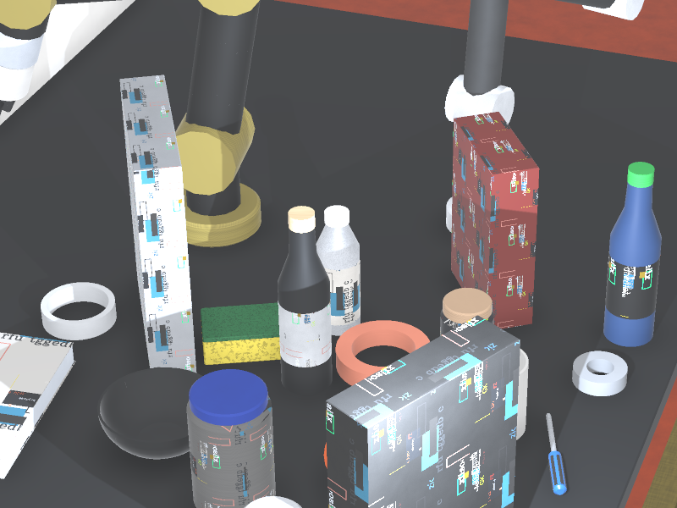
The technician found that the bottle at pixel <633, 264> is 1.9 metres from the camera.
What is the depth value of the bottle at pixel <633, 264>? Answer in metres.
1.9
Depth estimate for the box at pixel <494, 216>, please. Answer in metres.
1.9
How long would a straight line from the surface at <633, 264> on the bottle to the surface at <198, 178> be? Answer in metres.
0.5
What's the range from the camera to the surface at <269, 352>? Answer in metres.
1.9
